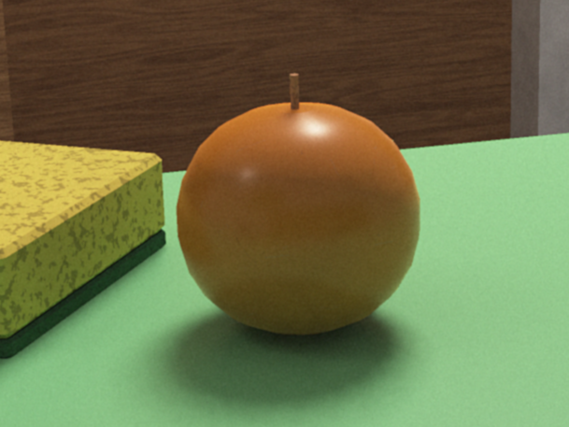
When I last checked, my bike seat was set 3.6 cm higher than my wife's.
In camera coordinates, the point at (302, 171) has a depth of 45 cm.
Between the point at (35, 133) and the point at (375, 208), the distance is 227.2 cm.
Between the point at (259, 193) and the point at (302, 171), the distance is 1.3 cm.
